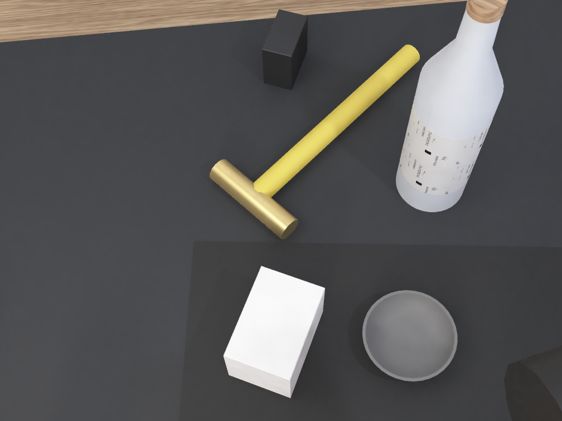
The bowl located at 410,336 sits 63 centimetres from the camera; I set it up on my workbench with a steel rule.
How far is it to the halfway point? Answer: 31.5 centimetres.
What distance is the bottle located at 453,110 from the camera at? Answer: Approximately 55 centimetres.
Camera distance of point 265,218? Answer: Approximately 66.5 centimetres.
